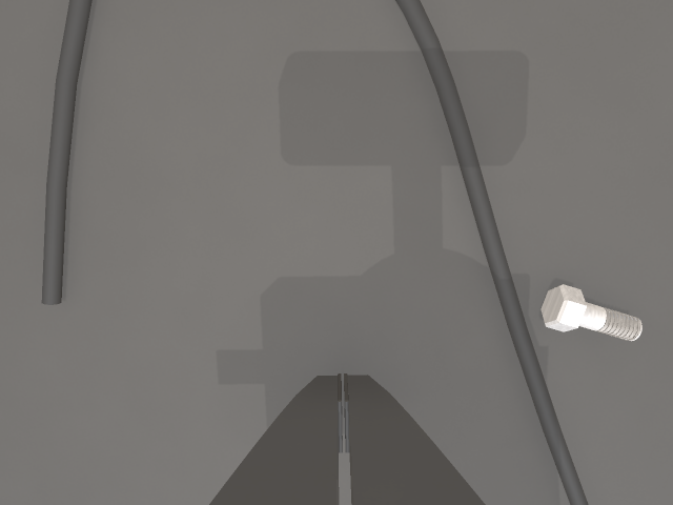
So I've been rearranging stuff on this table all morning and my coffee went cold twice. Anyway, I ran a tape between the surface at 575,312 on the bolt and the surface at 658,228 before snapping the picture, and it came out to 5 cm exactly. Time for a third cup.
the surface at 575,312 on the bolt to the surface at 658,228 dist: 5 cm
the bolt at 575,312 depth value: 17 cm
